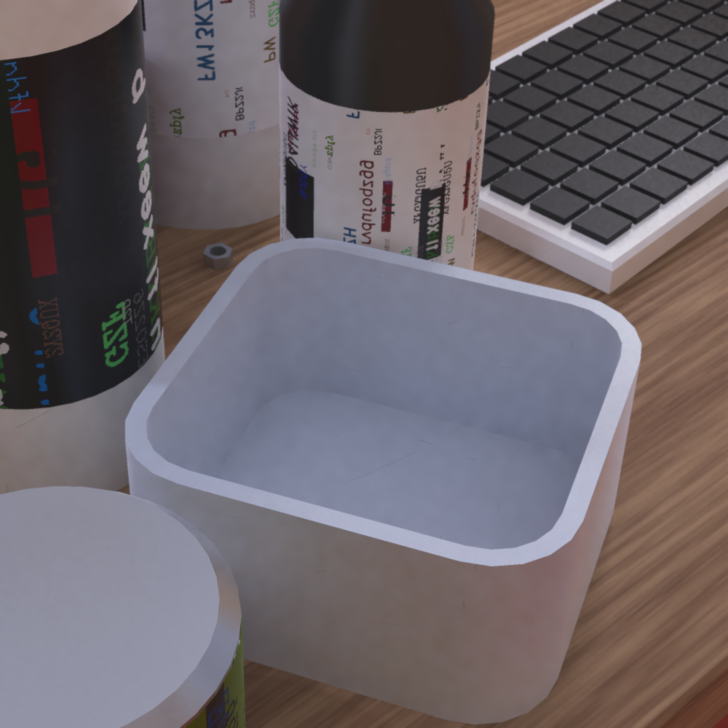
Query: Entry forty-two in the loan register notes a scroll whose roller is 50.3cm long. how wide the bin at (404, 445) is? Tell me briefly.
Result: Just about 14.1cm.
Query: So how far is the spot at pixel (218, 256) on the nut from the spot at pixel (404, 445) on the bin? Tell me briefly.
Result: Around 12cm, point to point.
